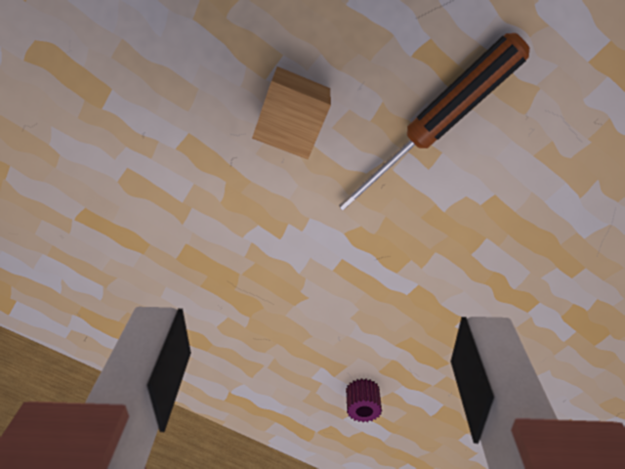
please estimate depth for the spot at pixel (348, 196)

26.9cm

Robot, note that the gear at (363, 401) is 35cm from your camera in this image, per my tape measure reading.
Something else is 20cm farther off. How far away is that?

55cm

